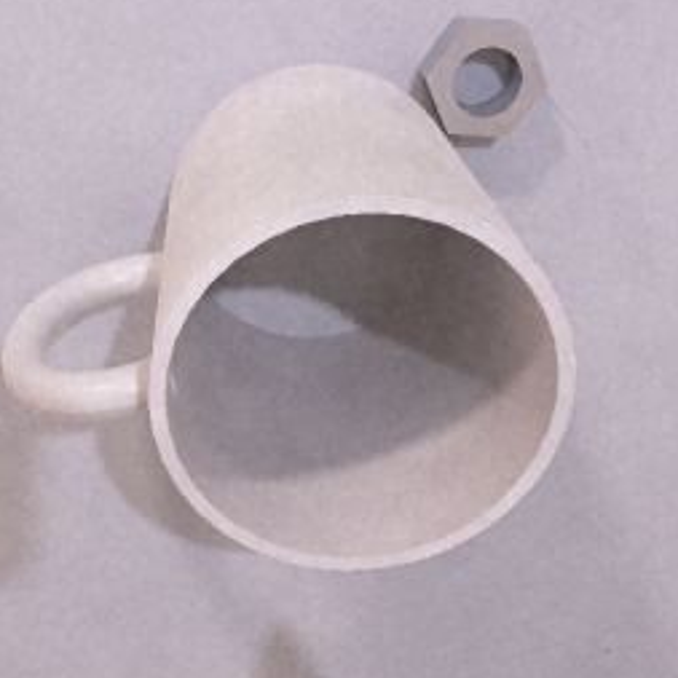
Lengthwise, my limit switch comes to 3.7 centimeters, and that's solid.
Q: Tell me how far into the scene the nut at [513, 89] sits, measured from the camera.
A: The nut at [513, 89] sits about 27.7 centimeters away.
